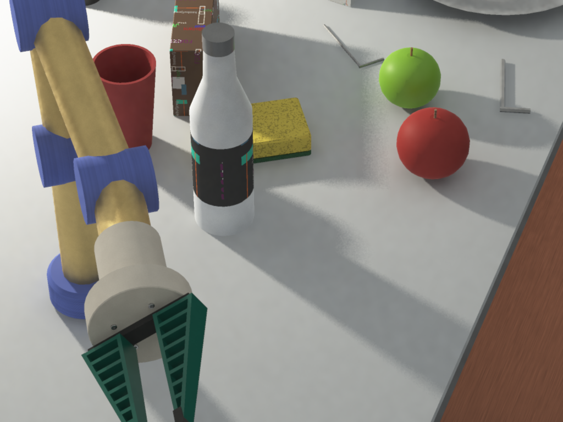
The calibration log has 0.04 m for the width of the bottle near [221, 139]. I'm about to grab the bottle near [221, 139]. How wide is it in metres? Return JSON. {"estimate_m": 0.04}
